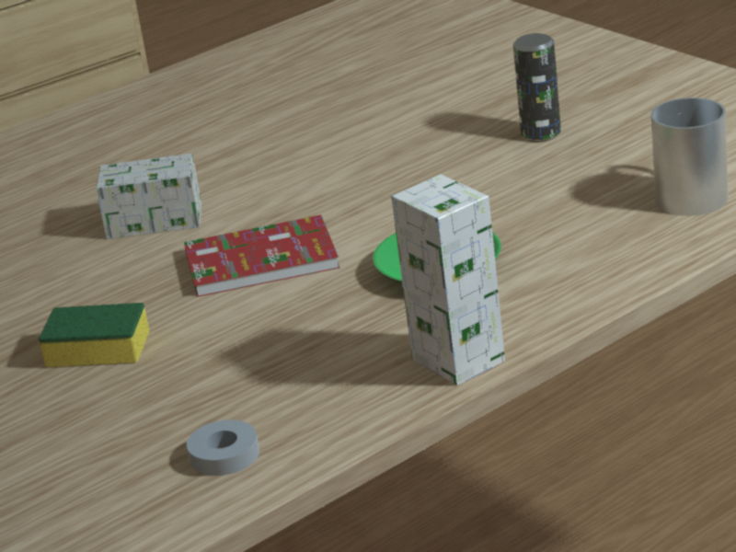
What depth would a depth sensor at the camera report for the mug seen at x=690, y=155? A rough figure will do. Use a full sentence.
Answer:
The mug seen at x=690, y=155 has a depth from the camera of 214 centimeters.
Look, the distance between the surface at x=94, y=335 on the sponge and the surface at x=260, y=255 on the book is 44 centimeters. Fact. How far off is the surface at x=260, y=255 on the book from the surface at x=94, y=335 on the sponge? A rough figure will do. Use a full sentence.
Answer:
The surface at x=94, y=335 on the sponge and the surface at x=260, y=255 on the book are 44 centimeters apart.
